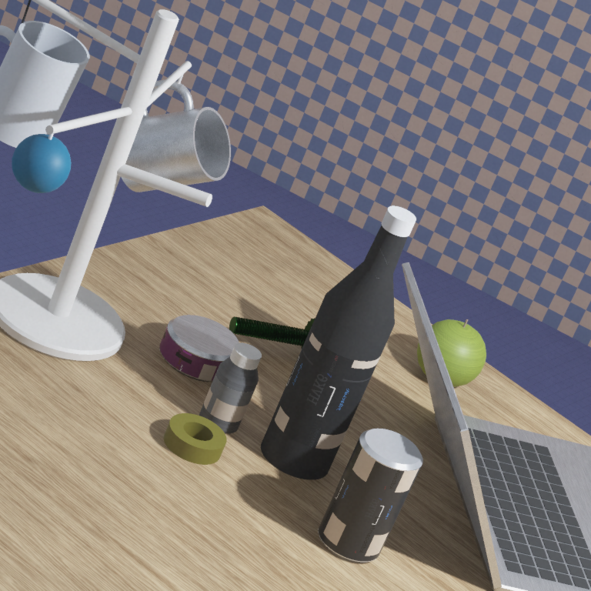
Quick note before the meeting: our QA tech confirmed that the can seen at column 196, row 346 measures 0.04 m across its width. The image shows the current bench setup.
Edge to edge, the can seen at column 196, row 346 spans 0.04 m.
